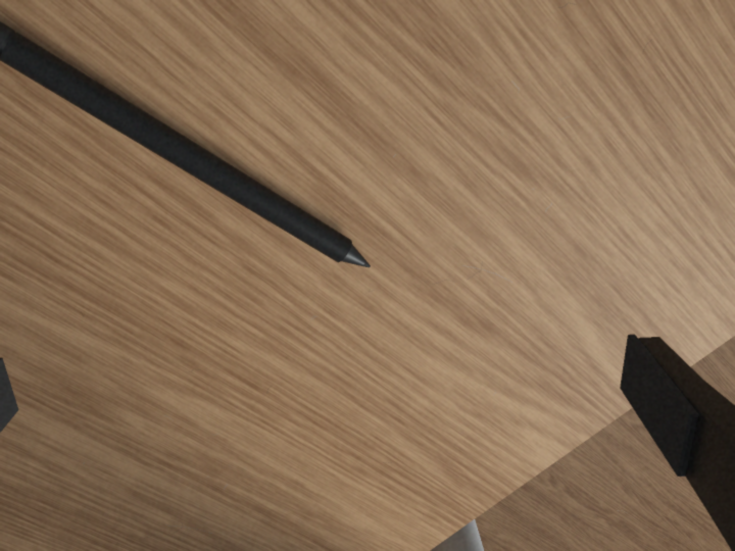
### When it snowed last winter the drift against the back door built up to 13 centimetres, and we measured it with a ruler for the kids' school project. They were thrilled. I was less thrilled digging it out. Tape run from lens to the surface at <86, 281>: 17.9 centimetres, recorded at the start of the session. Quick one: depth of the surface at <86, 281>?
From what you told me, 17.9 centimetres.

